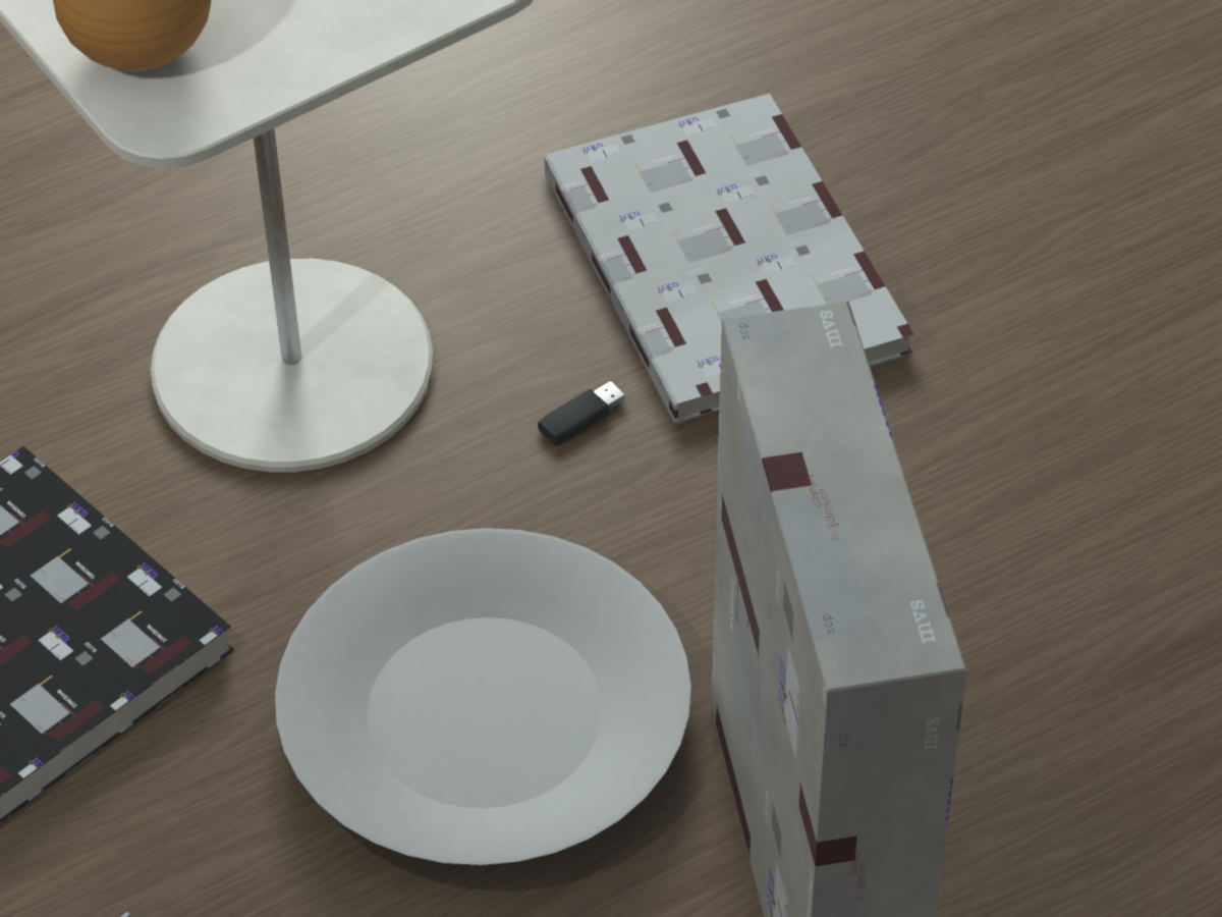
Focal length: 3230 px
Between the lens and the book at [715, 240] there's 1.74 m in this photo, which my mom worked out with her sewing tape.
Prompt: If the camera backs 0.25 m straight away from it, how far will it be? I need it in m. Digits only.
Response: 1.99

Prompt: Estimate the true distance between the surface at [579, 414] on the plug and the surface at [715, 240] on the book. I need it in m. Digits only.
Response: 0.14

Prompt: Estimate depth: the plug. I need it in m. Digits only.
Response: 1.67

